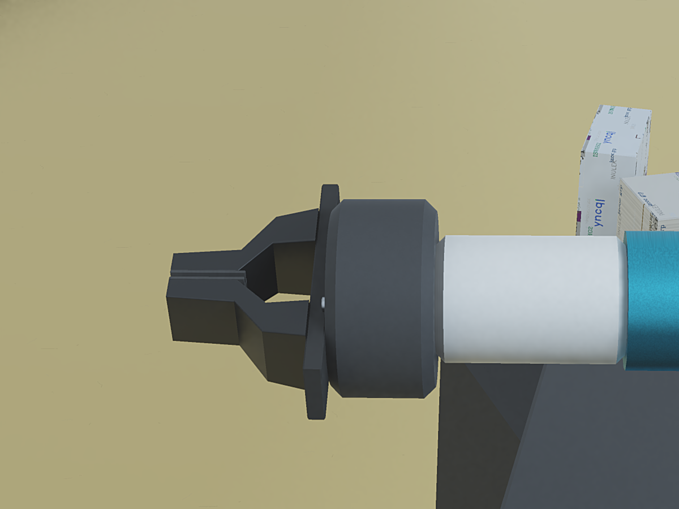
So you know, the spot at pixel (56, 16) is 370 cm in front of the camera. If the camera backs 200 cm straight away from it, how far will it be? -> 570 cm
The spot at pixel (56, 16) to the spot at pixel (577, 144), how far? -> 101.9 cm
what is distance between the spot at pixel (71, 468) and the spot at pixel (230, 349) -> 32.5 cm
